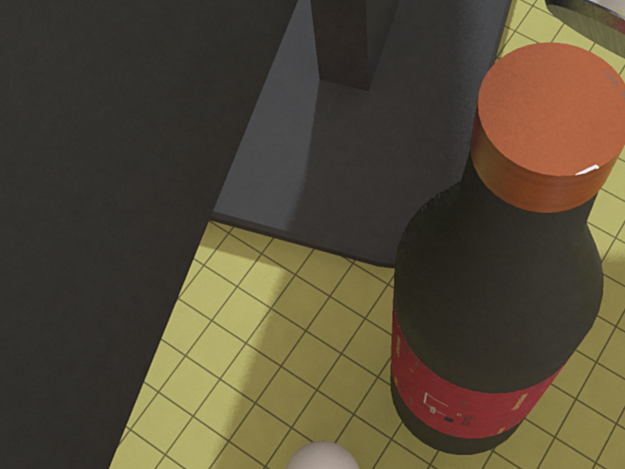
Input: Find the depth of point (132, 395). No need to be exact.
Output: I'd say 30 centimetres.
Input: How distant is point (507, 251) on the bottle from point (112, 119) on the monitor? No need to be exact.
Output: Approximately 10 centimetres.
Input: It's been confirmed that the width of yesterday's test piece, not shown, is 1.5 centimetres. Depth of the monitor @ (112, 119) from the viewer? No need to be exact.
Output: Somewhere near 23 centimetres.
